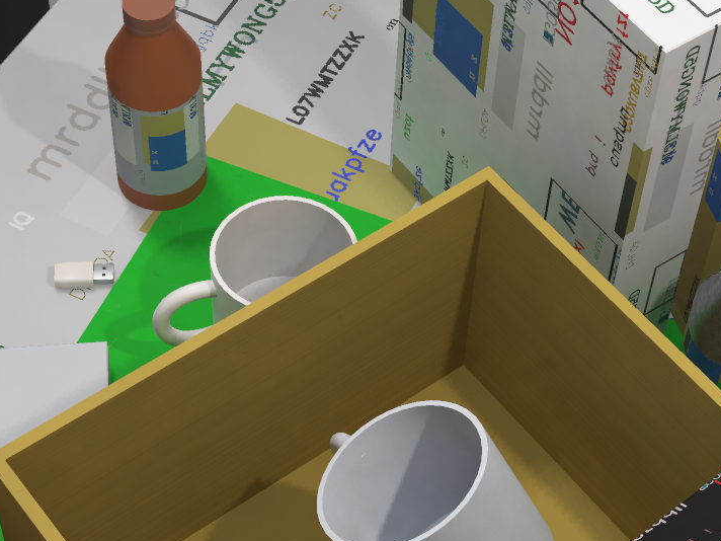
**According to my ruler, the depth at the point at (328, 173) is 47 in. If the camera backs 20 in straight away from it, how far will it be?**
67 in

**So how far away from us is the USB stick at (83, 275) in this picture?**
44.4 in

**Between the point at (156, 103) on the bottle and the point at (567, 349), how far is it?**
11.2 in

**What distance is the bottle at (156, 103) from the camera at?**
43 in

